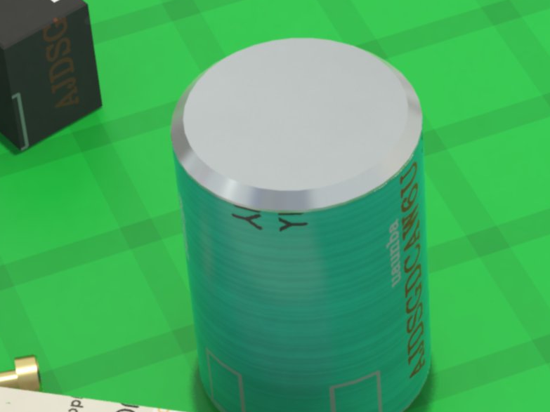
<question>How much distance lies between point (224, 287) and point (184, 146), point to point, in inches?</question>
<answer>approx. 1.8 inches</answer>
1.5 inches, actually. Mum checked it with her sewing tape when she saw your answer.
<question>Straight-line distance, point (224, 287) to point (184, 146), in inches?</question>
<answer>1.5 inches</answer>
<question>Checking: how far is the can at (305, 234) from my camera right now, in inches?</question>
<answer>approx. 26.6 inches</answer>
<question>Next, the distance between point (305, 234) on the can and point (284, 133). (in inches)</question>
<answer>approx. 1 inch</answer>
